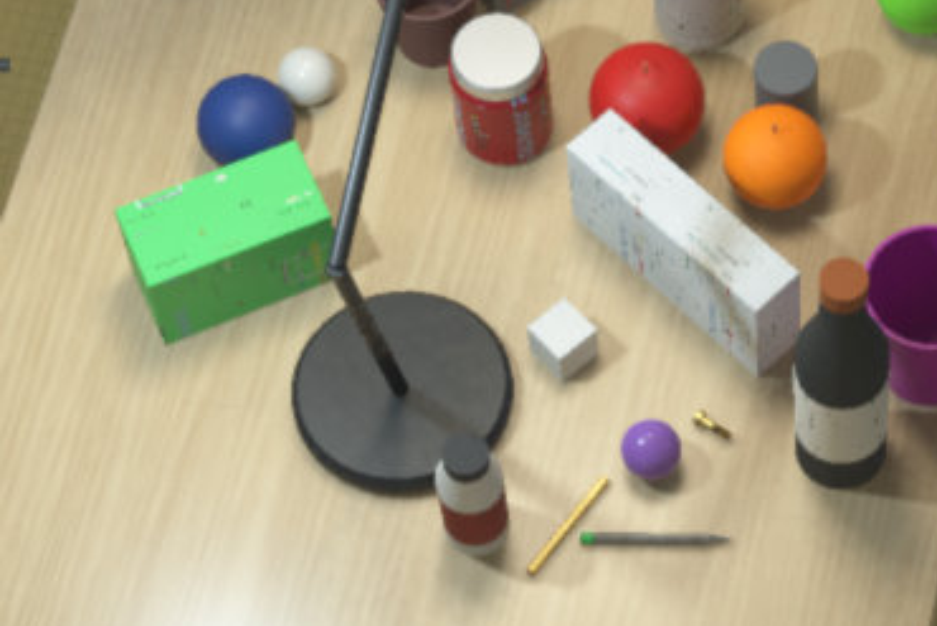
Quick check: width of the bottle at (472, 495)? 0.04 m
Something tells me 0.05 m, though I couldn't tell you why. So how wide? 0.04 m
